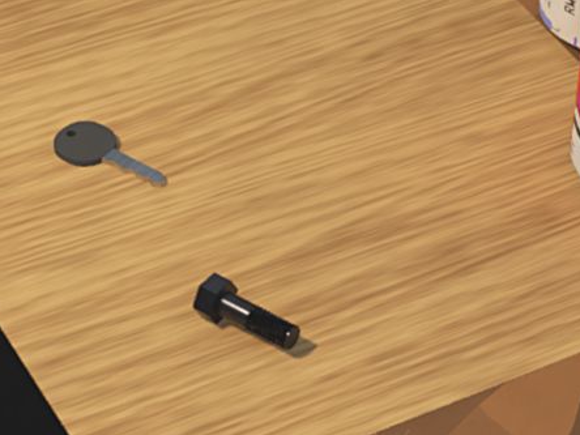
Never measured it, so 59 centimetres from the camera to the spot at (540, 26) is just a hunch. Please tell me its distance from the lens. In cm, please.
103.3 centimetres

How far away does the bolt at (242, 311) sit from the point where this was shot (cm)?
88.4 centimetres

